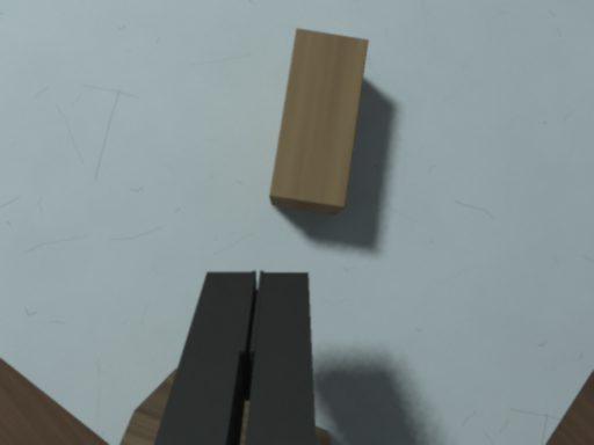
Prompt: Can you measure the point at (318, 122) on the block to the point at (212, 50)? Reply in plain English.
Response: Between the point at (318, 122) on the block and the point at (212, 50), the distance is 0.064 m.

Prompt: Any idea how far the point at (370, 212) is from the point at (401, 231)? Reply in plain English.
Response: The vector from the point at (370, 212) to the point at (401, 231) has a length of 0.015 m.

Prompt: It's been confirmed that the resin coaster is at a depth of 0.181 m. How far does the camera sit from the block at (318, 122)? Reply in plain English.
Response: The block at (318, 122) is at a depth of 0.137 m.

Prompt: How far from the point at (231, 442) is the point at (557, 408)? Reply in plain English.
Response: Between the point at (557, 408) and the point at (231, 442), the distance is 0.147 m.

